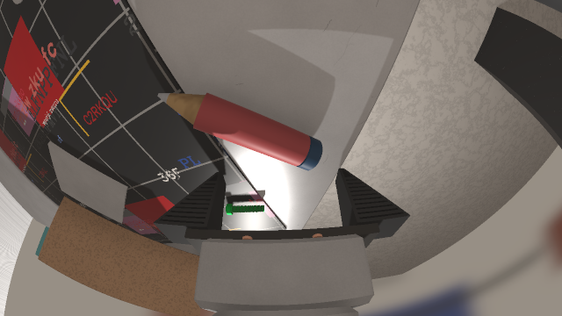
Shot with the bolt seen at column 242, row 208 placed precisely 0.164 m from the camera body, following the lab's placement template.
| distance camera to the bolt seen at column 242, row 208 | 0.164 m. |
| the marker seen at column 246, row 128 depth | 0.095 m. |
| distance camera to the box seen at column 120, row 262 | 0.192 m. |
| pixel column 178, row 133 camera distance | 0.116 m. |
